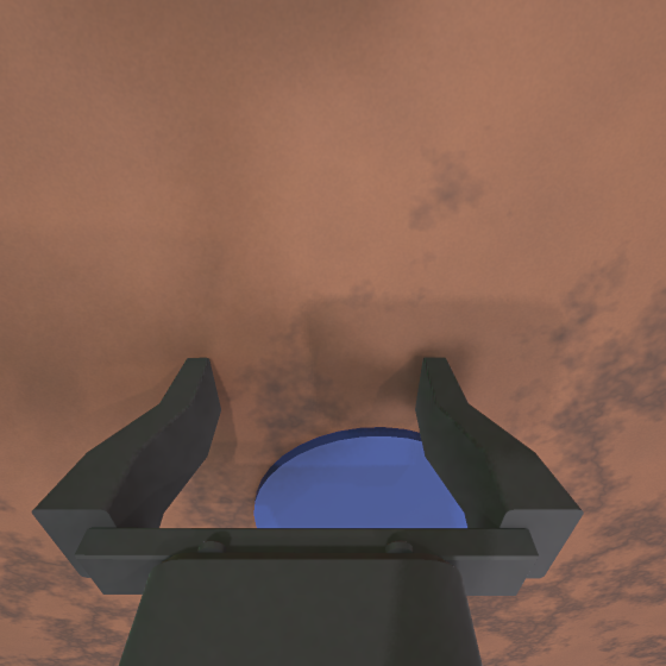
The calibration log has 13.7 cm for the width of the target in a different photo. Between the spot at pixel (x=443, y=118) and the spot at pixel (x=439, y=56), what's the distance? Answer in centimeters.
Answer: roughly 1.1 centimeters
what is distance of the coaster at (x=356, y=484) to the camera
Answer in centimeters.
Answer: roughly 14.7 centimeters
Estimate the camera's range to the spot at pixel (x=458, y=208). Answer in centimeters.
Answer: roughly 9.9 centimeters
